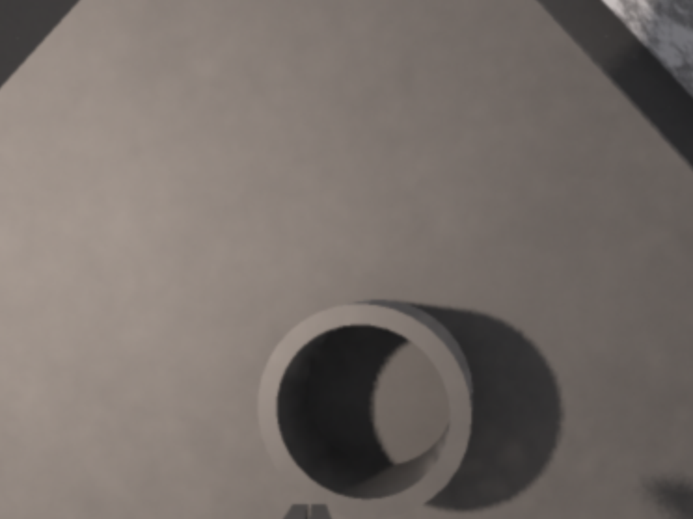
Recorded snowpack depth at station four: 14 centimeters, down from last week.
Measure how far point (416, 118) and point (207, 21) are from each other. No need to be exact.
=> Roughly 12 centimeters in a straight line.
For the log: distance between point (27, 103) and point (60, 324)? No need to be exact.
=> 13 centimeters or so.
